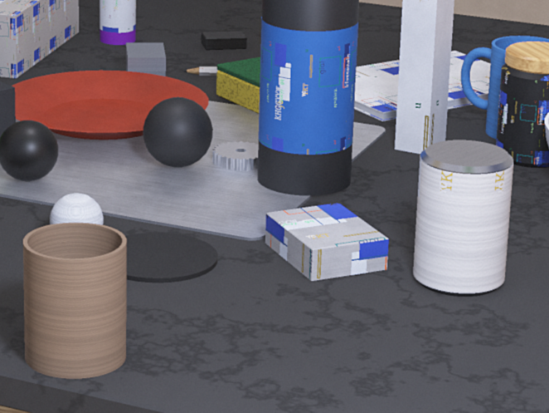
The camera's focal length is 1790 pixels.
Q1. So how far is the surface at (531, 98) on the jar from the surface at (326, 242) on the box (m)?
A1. 0.35 m

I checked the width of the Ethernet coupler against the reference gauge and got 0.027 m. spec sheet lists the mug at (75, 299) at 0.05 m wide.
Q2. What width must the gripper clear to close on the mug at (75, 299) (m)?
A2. 0.05 m

